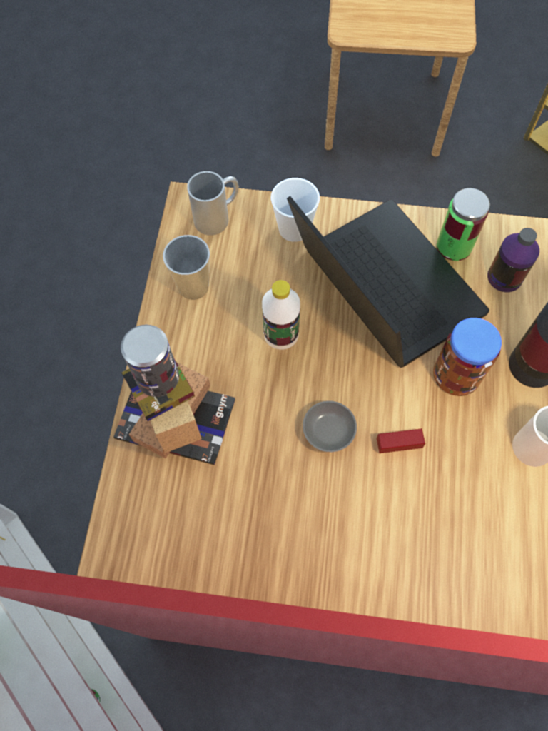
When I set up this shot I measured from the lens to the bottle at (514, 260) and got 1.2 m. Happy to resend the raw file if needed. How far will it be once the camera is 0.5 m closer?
0.7 m.

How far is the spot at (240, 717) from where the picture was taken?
Approx. 1.682 m.

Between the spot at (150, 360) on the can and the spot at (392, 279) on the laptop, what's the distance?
Approx. 0.548 m.

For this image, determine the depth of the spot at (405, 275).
Approx. 1.29 m.

